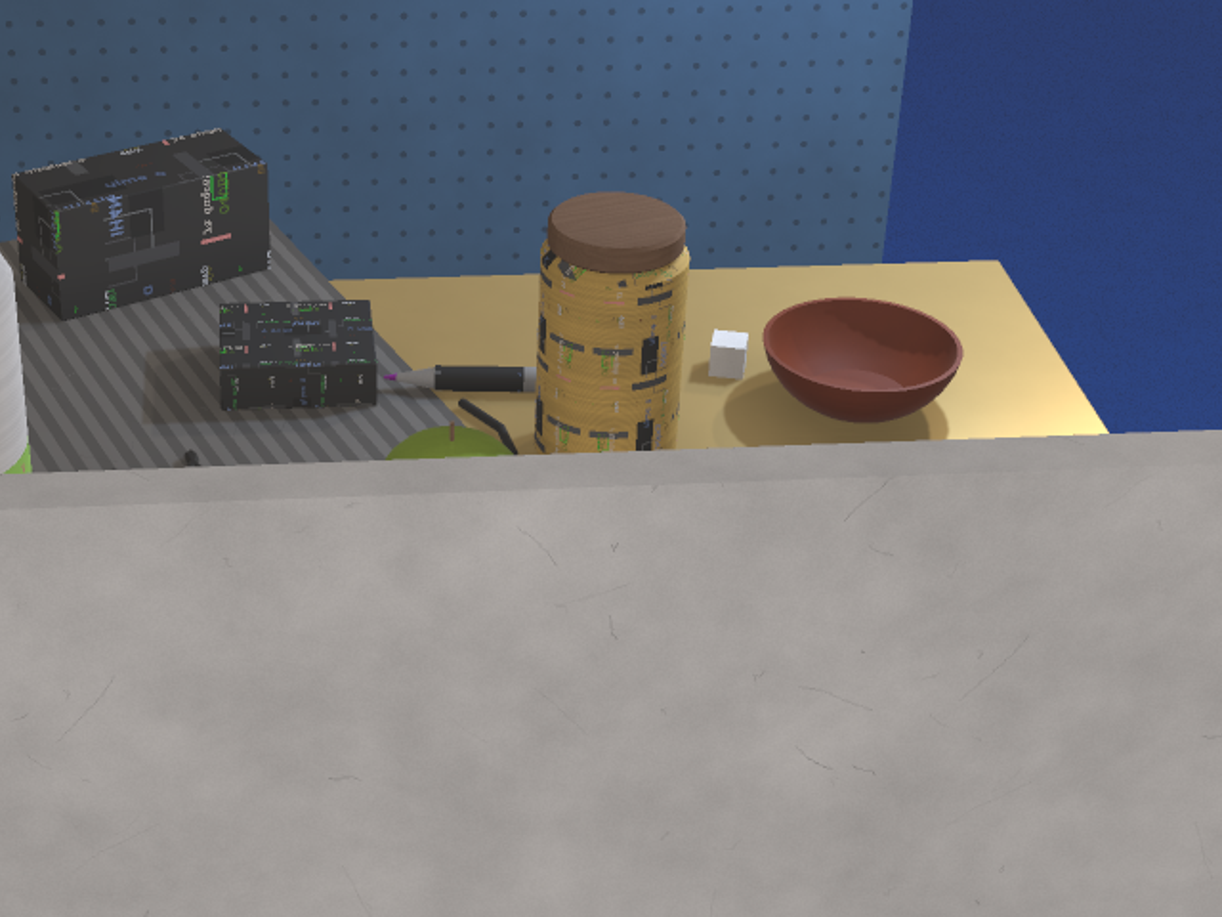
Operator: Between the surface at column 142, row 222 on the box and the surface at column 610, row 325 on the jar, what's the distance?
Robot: around 0.35 meters
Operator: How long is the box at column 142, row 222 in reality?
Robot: around 0.16 meters
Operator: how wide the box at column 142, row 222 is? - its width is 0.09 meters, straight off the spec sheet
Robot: 0.09 meters
